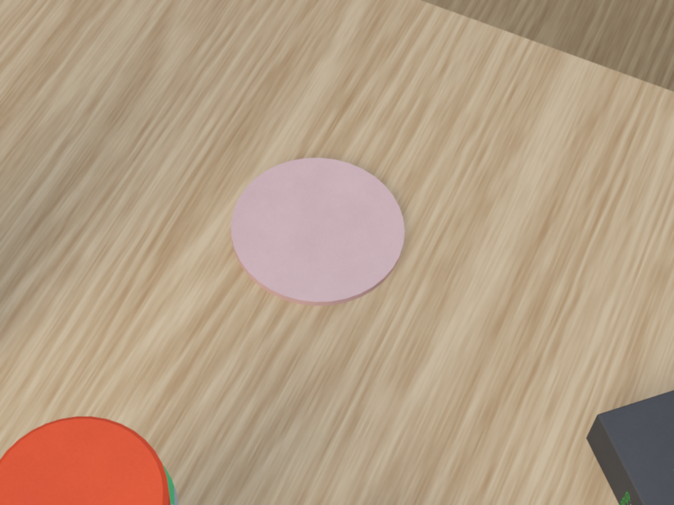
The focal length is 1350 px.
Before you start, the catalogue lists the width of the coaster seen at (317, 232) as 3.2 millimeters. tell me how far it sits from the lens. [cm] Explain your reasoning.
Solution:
3.2 millimeters can't be right, so I'll go by the picture.
Actual size: about 9.0 cm
Edges: (231, 231), (404, 231)
Size in the image = 404 - 231 = 173 px
Distance = focal length * actual size / size in the image = 1350 * 9.0 / 173 = 70.2 cm
